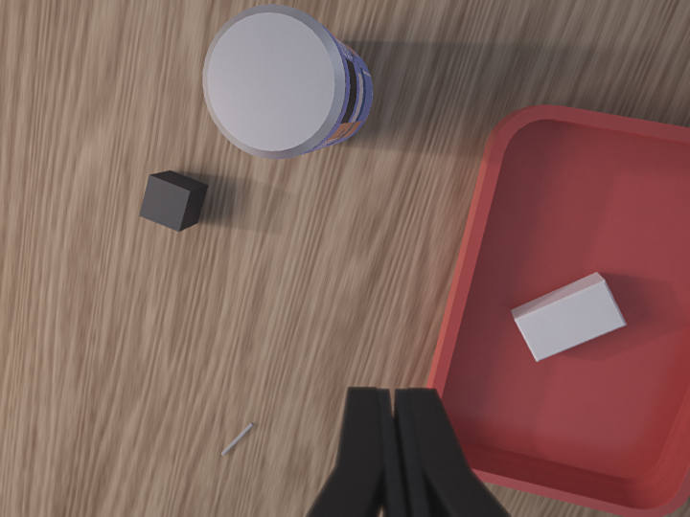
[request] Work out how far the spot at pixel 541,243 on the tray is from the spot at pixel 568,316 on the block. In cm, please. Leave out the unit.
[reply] 5
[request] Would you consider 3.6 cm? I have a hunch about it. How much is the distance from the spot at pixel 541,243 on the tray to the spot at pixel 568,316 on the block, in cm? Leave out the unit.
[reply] 5
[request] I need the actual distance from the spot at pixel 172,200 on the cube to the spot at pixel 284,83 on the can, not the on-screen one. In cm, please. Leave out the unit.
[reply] 15.5
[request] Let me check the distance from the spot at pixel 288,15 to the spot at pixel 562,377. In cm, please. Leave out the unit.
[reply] 29.6
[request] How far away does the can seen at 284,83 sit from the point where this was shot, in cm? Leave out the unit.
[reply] 23
